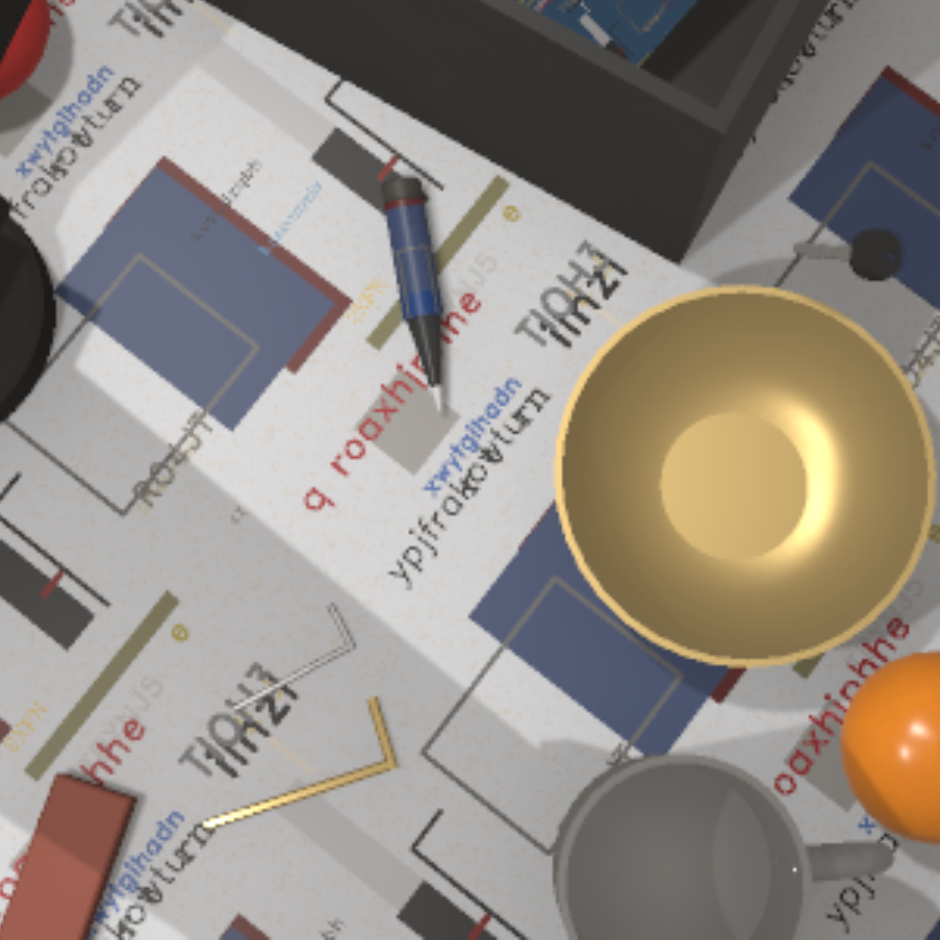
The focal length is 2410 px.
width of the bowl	148 mm
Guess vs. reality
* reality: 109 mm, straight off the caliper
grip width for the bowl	109 mm
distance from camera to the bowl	724 mm
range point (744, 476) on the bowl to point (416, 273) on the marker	116 mm
